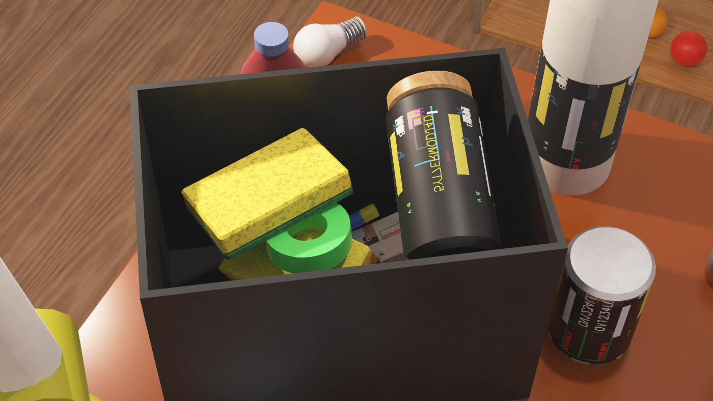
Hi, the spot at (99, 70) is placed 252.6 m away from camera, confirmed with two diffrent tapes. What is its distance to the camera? About 252.6 centimetres, going by the photo. Is 252.6 m a typo?
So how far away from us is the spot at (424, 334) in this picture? about 91.3 centimetres
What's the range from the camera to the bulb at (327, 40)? about 122.5 centimetres
